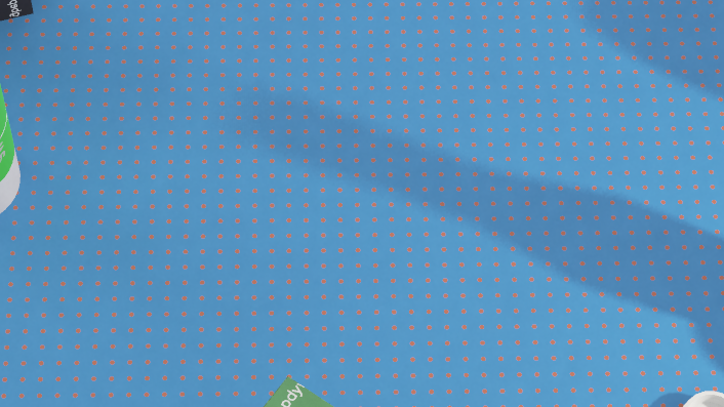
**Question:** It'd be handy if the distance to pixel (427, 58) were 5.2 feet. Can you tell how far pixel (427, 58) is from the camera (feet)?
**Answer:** Close to 6.1 feet.

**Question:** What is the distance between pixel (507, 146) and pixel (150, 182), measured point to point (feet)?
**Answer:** Around 0.9 feet.

